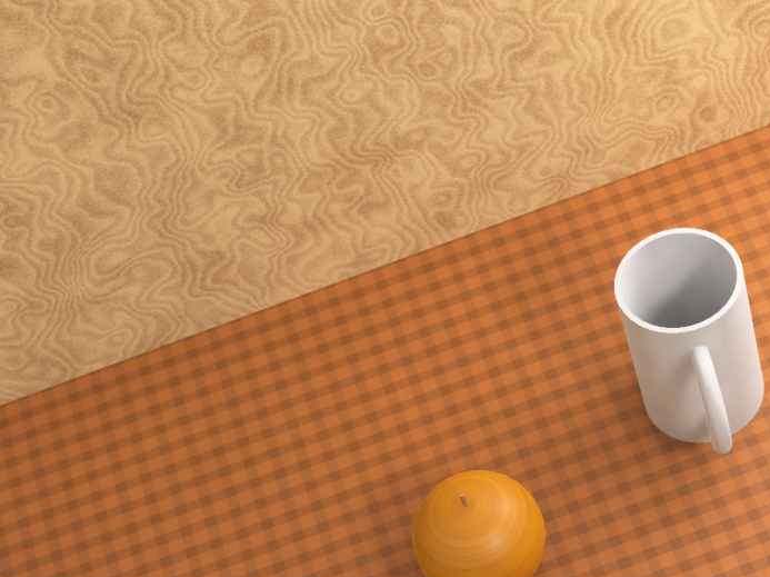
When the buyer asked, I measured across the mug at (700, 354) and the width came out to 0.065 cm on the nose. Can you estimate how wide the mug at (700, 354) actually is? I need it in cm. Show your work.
0.065 cm can't be right, so I'll go by the picture.
Distance from the camera ≈ 117.1 cm
Endpoints: (632, 353), (754, 330)
Size in the image = √((754 − 632)² + (353 − 330)²) = 124 px
Focal length ≈ 2260 px
Physical size = distance from the camera × size in the image / focal length = 117.1 × 124 / 2260 = 6.4 cm
